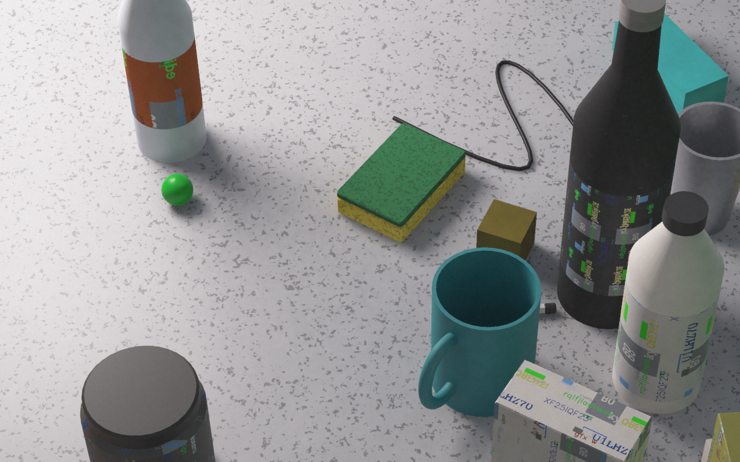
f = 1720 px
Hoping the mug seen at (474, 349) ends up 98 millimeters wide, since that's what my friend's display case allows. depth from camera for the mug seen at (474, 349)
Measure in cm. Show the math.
Physical size ≈ 7.7 cm
Edges: (431, 324), (536, 339)
Size in pixels = √((536 − 431)² + (339 − 324)²) = 106 px
Distance from the camera = focal length × physical size ÷ size in pixels = 1720 × 7.7 ÷ 106 = 124.9 cm
